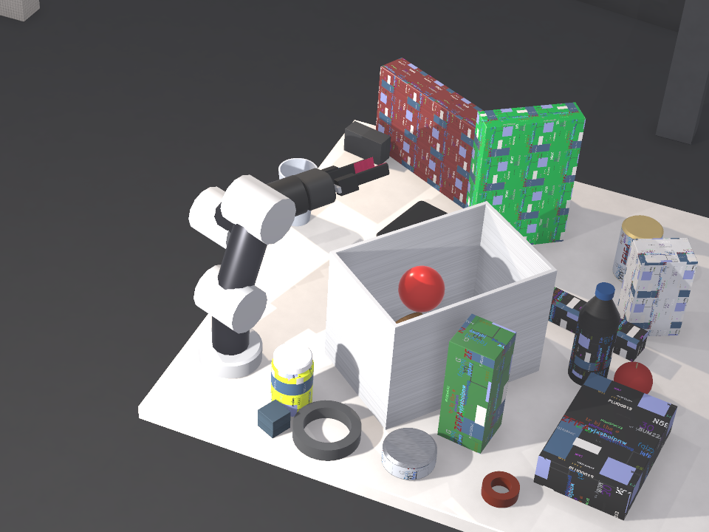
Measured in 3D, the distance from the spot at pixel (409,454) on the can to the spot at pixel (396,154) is 0.82 m.
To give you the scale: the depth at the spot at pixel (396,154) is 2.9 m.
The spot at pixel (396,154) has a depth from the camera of 2.9 m.
